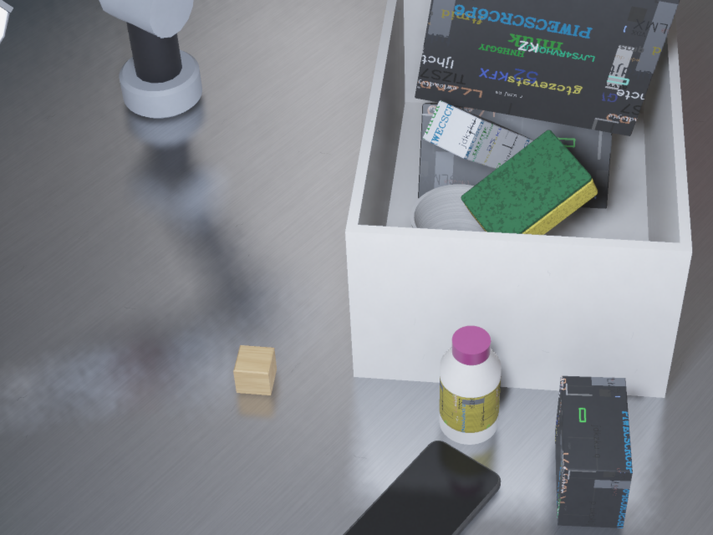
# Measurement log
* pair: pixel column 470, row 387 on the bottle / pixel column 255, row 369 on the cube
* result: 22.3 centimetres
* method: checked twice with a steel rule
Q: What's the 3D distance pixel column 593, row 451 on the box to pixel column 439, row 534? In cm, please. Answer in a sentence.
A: It comes to 15.9 centimetres.
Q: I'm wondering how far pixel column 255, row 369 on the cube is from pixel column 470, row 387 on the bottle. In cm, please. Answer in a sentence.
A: It's 22.3 centimetres.
